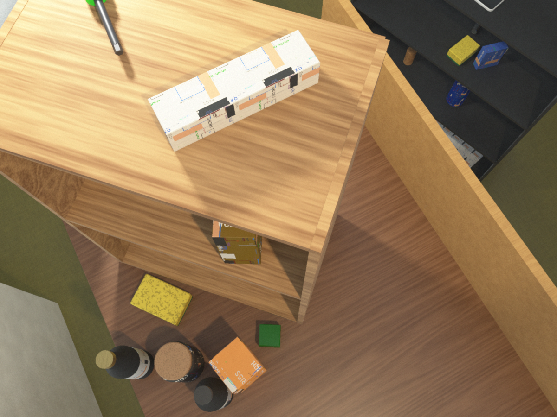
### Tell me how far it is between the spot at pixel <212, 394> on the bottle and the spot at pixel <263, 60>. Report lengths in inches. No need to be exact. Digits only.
23

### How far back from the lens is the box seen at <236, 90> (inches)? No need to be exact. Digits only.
21

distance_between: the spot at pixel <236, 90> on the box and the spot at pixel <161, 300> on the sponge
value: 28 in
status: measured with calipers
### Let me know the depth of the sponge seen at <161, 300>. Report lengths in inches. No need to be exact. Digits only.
45

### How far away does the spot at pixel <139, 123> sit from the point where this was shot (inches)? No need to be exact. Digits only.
23

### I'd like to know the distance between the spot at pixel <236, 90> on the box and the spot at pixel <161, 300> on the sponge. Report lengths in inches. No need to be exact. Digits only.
28

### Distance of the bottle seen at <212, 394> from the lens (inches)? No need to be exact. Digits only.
35

